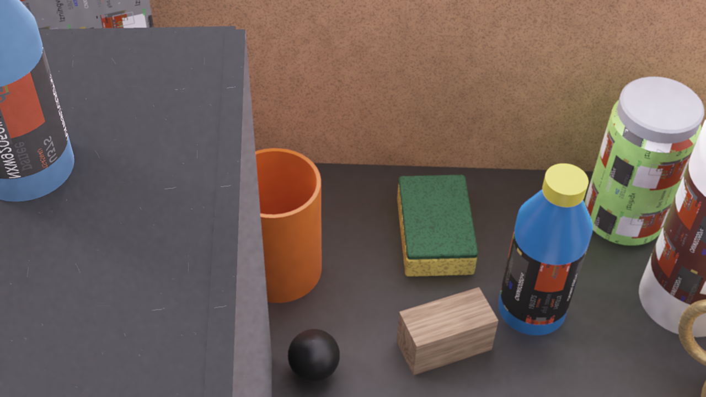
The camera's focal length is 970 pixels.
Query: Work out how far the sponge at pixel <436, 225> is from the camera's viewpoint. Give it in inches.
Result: 32 inches
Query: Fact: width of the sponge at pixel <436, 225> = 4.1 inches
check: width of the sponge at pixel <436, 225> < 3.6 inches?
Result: no
